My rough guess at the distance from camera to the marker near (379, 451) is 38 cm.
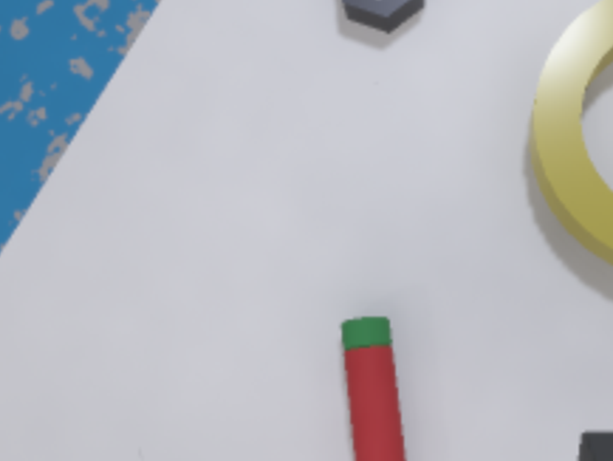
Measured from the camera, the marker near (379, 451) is 33 cm away.
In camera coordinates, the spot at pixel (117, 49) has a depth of 39 cm.
